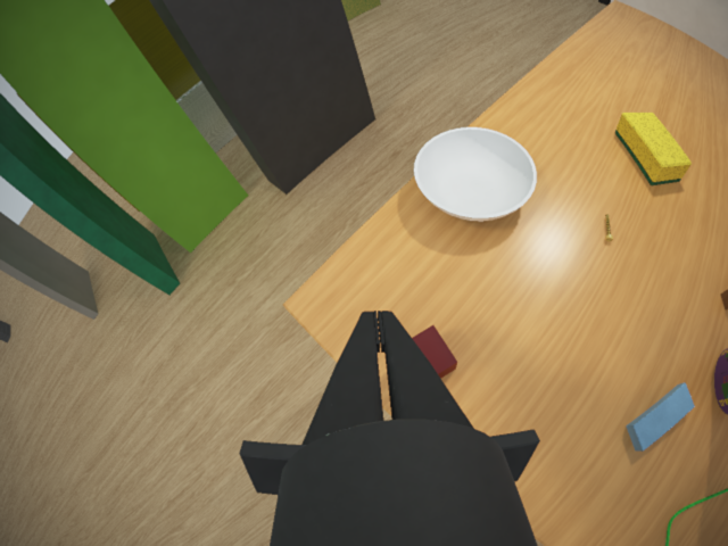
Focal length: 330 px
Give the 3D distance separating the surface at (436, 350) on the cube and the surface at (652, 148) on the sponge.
320 millimetres
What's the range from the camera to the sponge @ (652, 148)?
243 millimetres
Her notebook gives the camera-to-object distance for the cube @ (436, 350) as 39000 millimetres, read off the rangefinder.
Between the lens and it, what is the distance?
It looks closer to 221 millimetres, so I'd double-check that 39000 millimetres.
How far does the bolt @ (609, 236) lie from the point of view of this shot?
247 millimetres
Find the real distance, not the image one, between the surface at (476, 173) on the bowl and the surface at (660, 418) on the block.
283 millimetres
